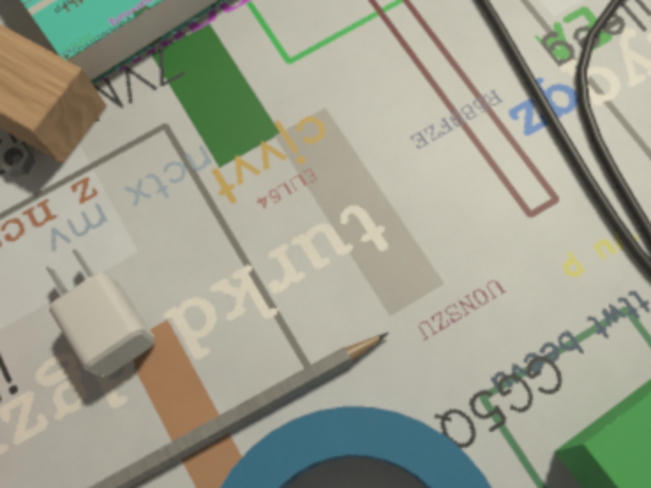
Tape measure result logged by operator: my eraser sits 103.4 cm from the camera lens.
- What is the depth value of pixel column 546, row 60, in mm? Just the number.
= 333
